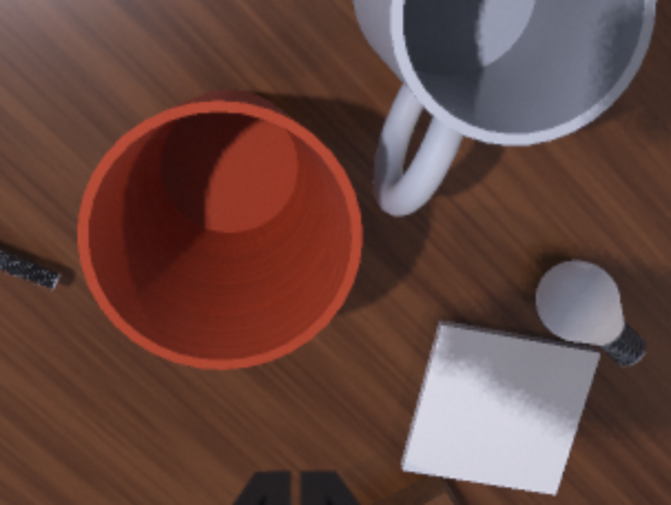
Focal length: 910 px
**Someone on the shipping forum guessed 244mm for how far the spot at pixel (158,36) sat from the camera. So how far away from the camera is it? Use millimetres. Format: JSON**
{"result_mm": 315}

